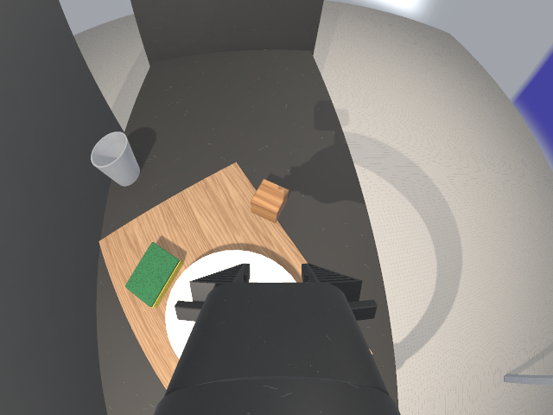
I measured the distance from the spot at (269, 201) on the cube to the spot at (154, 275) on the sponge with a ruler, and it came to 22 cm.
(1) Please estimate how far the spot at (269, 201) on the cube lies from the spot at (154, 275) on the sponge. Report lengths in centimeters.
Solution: 22 cm
